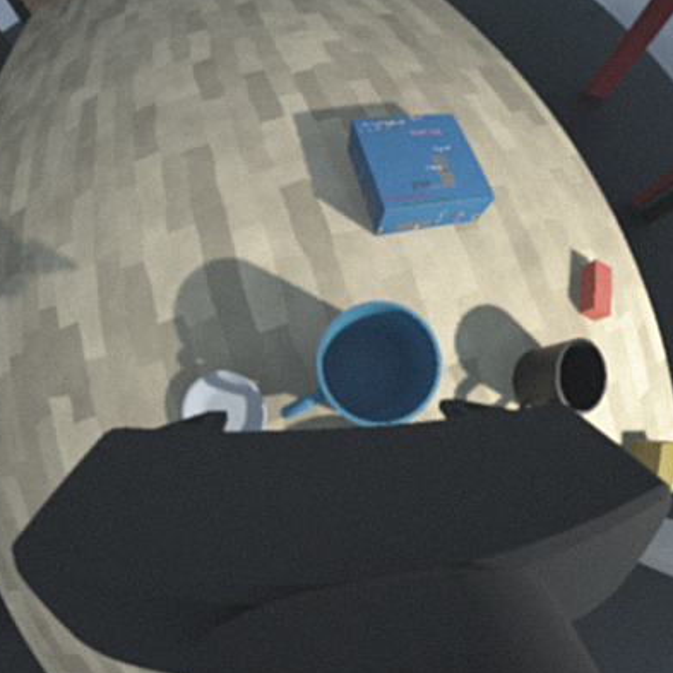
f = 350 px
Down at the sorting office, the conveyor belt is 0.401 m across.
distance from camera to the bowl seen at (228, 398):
0.307 m
